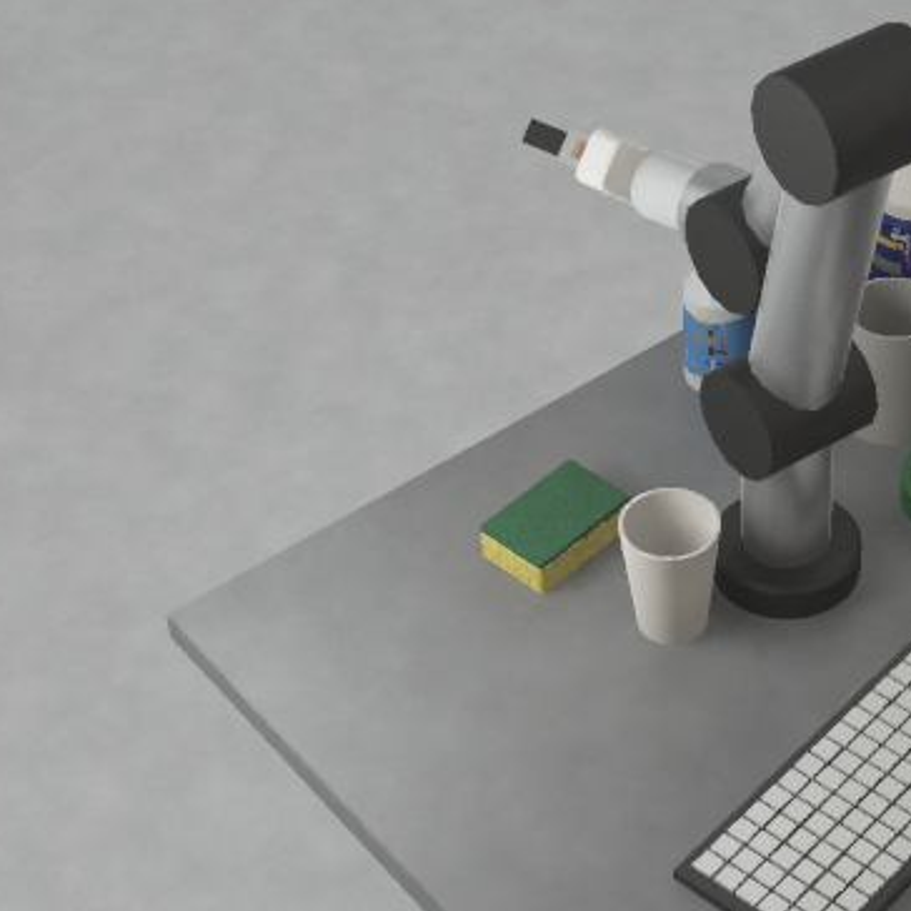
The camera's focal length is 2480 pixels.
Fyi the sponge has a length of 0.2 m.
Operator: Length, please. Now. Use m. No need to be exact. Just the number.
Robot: 0.2
